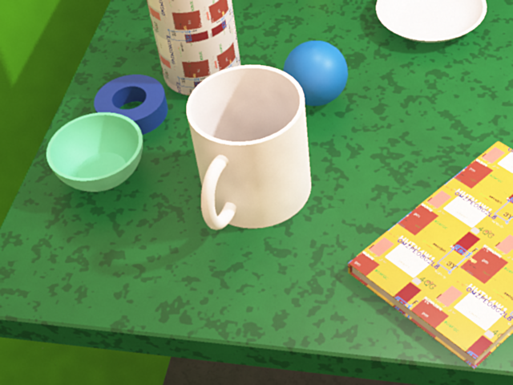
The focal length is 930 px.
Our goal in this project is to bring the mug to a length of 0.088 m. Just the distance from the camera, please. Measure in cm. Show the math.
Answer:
Physical size: about 13.0 cm
Edges: (241, 65), (256, 227)
Size in the image = sqrt((256 - 241)^2 + (227 - 65)^2) = 163 px
Depth = focal length * physical size / size in the image = 930 * 13.0 / 163 = 74.2 cm
